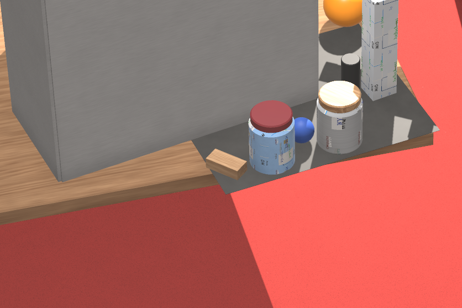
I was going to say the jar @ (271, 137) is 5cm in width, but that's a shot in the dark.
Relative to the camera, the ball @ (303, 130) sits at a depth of 389cm.
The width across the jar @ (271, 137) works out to 7cm.
